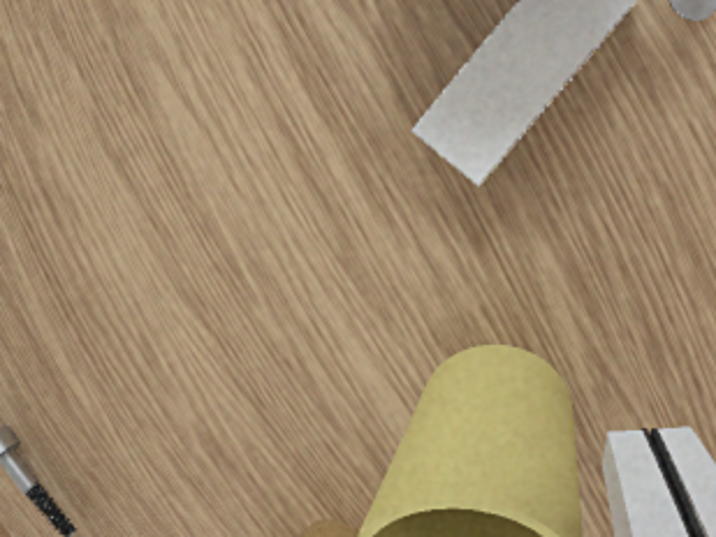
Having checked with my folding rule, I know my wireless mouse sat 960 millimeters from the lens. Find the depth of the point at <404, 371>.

251 millimeters

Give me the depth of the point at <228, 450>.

294 millimeters

